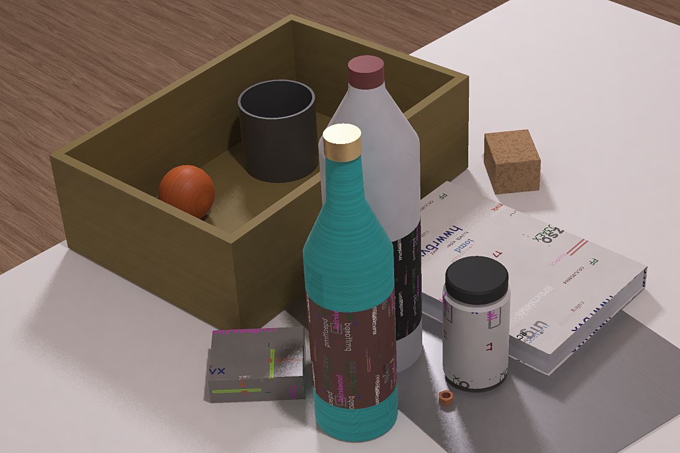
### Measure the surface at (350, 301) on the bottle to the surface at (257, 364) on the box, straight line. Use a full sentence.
Between the surface at (350, 301) on the bottle and the surface at (257, 364) on the box, the distance is 18 cm.

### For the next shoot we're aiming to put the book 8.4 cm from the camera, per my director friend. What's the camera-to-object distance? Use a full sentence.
The camera sees the book at a depth of 137 cm.

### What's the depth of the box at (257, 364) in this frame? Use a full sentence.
Seen from the camera, the box at (257, 364) lies at a depth of 127.8 cm.

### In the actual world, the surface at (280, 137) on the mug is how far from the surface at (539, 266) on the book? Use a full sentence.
The segment joining the surface at (280, 137) on the mug and the surface at (539, 266) on the book has a length of 33.5 cm.

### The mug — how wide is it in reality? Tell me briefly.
The true width of the mug is 8.5 cm.

